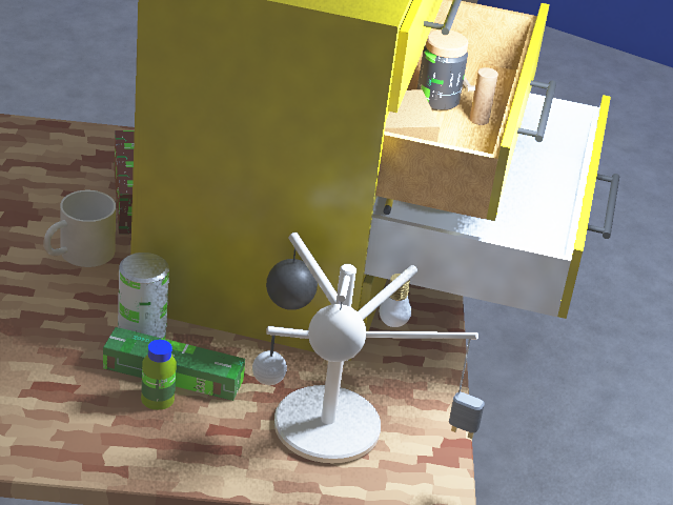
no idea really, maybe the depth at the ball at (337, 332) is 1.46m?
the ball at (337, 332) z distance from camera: 1.74m
